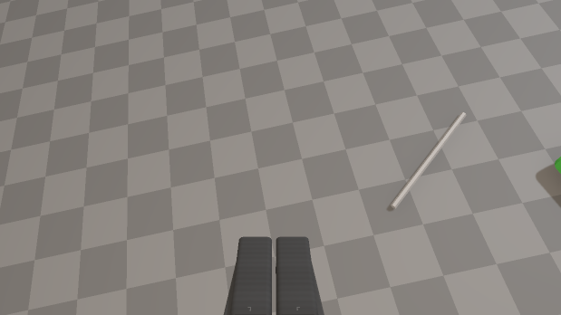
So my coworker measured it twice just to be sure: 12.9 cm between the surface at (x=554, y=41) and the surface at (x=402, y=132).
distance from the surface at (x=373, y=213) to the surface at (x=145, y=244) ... 13.3 cm.
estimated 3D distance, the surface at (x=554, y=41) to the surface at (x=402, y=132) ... 12.9 cm.
